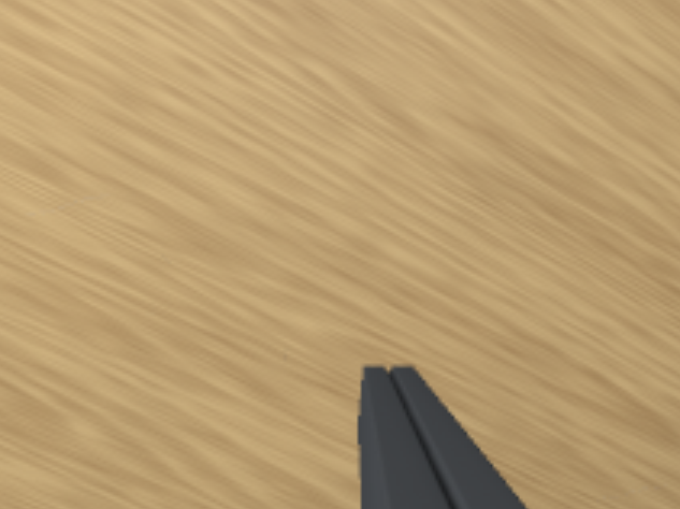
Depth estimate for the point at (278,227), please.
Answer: 23.6 cm.
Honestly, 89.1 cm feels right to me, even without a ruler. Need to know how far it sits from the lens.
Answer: 23.6 cm.
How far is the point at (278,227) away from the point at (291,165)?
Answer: 2 cm.
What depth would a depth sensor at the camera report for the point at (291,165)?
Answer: 22.7 cm.
